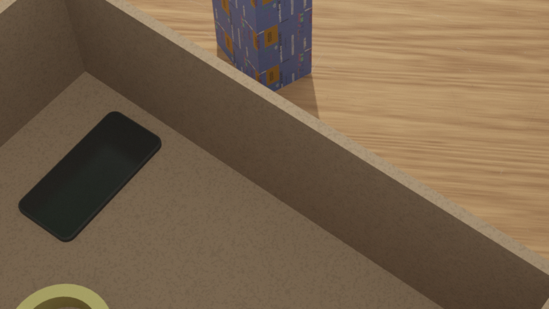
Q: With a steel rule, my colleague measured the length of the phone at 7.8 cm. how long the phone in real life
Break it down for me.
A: Real span = 7.8 cm (from the question)
There's nothing to calculate: the length is 7.8 cm.
